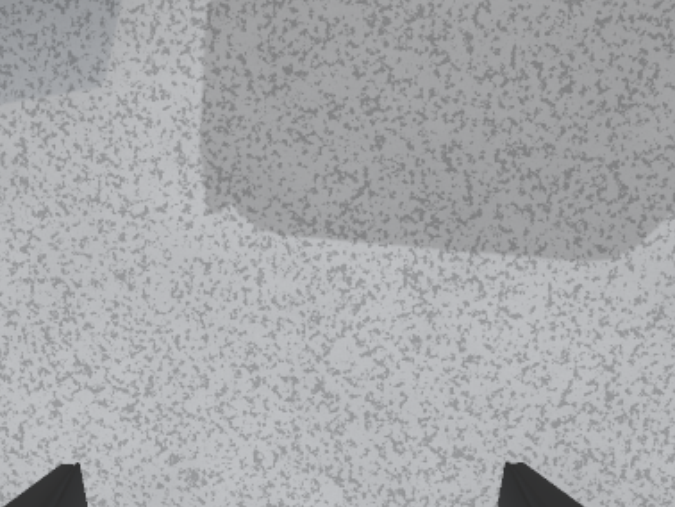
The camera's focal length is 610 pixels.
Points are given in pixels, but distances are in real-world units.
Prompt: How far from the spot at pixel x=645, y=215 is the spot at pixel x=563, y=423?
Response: 61 mm.

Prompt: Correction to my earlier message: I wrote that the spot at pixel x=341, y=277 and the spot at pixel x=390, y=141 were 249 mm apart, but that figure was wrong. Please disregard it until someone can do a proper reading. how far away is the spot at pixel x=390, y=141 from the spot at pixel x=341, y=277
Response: 39 mm.

